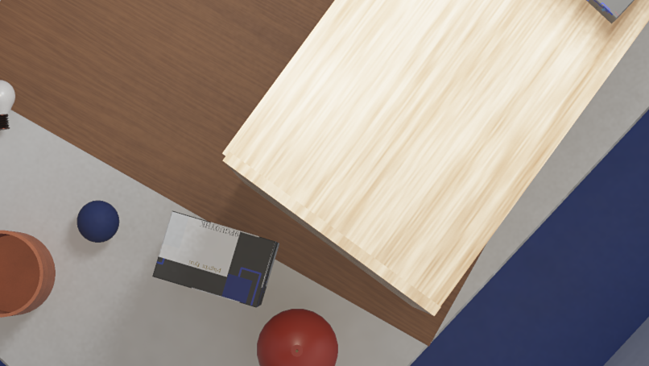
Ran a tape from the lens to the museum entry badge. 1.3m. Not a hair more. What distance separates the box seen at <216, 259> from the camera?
Roughly 2m from the viewpoint.
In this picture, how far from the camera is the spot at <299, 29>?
I'd say 2.2m.
